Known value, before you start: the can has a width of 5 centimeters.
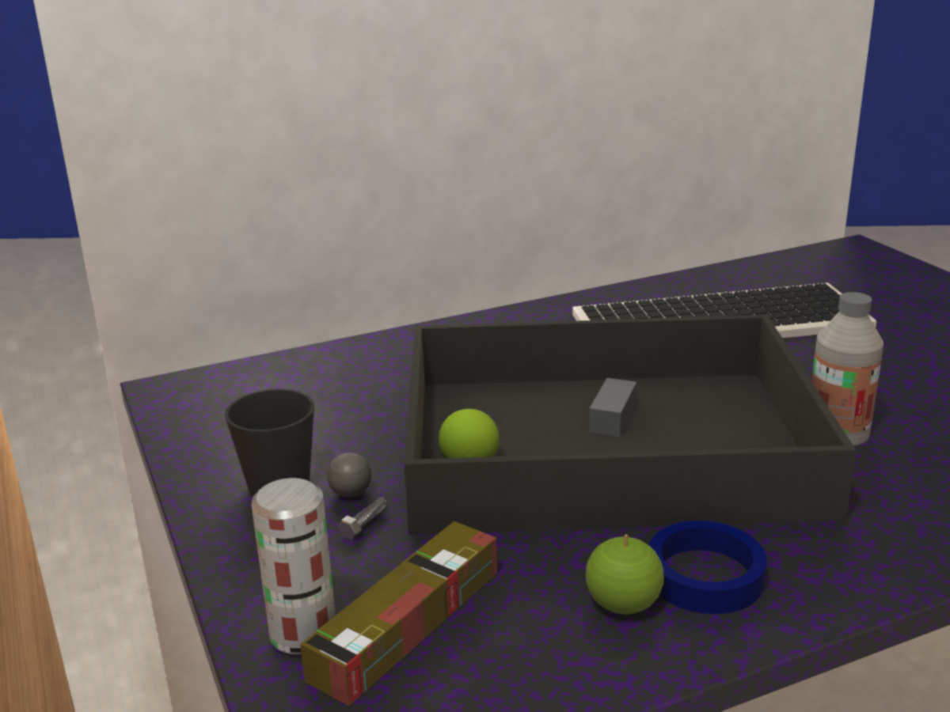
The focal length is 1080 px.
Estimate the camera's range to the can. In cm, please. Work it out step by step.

Physical span = 5.0 cm (given)
Edge pixels: (260, 570), (329, 562)
Apparent span = √((329 - 260)² + (570 - 562)²) = 69 px
Distance = focal length × physical span / apparent span = 1080 × 5.0 / 69 = 78.3 cm
